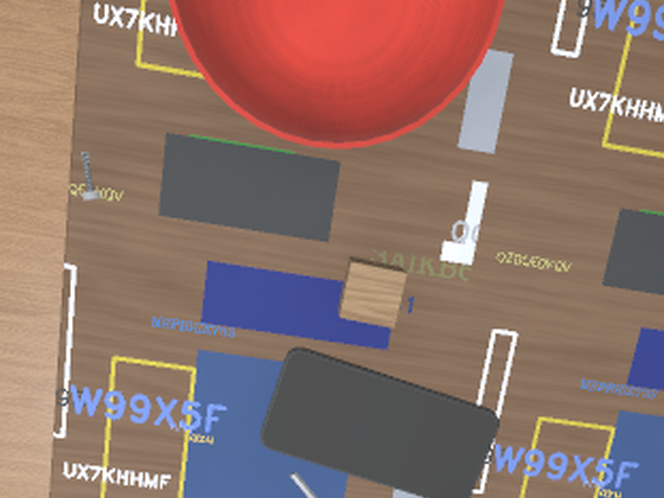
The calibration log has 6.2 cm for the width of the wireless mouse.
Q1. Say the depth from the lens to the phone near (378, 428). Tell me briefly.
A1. Roughly 41.1 cm.

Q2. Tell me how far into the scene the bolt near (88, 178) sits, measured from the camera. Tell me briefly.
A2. Roughly 40 cm from the viewpoint.

